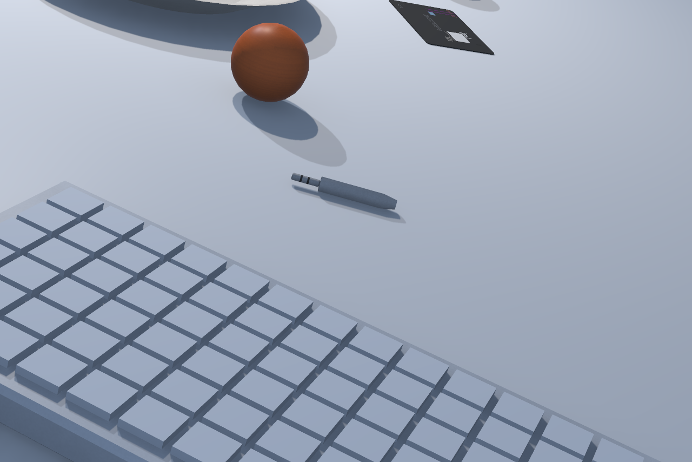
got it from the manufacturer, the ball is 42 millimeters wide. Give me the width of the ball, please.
42 millimeters
